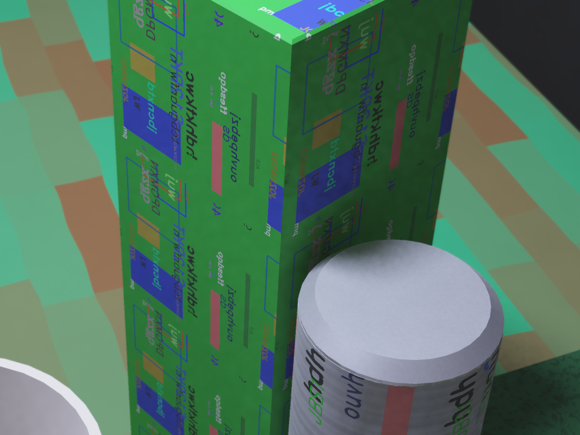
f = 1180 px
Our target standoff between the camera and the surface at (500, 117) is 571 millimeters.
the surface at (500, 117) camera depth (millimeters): 610
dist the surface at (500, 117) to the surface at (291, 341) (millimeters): 304
